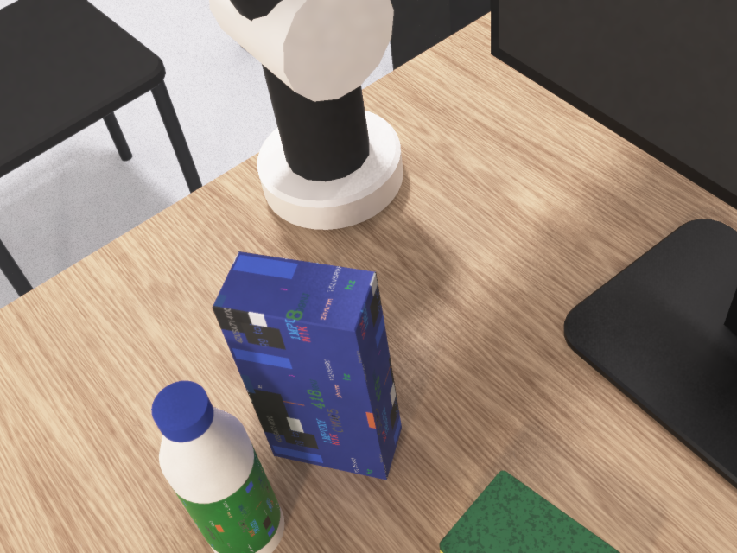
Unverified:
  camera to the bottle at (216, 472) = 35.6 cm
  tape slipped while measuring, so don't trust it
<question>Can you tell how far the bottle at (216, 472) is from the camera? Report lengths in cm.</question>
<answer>~47.4 cm</answer>
